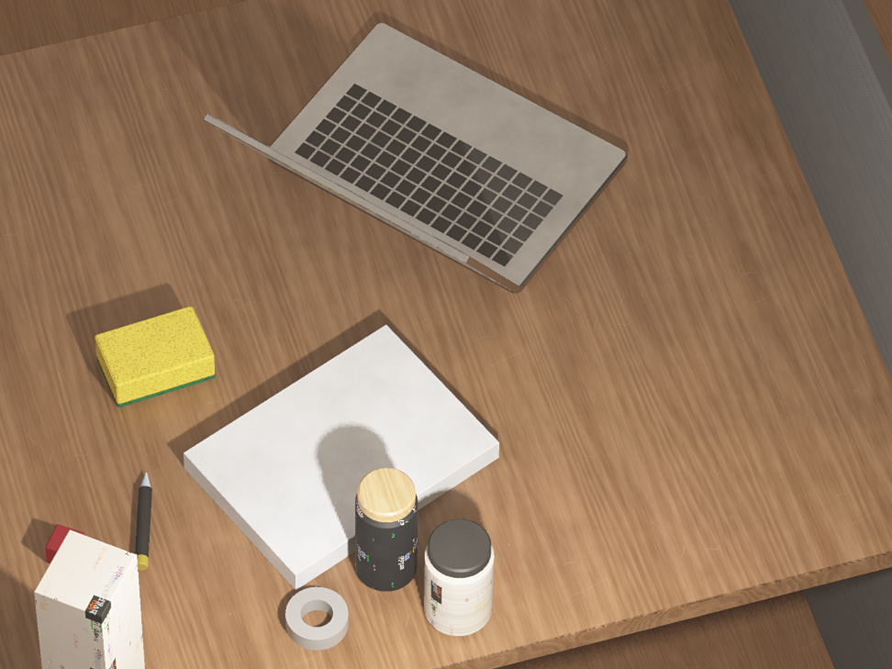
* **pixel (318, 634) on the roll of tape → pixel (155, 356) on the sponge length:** 36 centimetres
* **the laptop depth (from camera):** 522 centimetres
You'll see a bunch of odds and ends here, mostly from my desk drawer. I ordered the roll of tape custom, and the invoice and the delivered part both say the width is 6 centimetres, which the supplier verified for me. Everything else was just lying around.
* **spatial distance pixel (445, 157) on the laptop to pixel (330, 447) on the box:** 39 centimetres
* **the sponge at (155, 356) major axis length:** 11 centimetres
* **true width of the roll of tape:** 6 centimetres
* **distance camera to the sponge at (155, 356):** 495 centimetres
